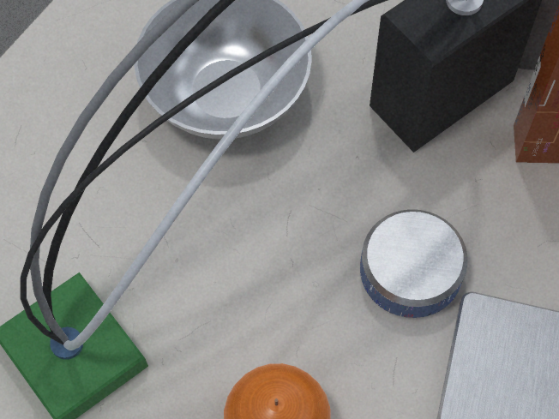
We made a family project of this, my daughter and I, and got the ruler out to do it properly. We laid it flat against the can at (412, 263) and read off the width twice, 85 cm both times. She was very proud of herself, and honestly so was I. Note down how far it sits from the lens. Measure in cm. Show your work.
85 cm can't be right, so I'll go by the picture.
True span ≈ 8.5 cm
Edge pixels: (360, 263), (466, 263)
Span in the image = 466 - 360 = 106 px
Focal length ≈ 1050 px
Depth = focal length * true span / span in the image = 1050 * 8.5 / 106 = 84.2 cm
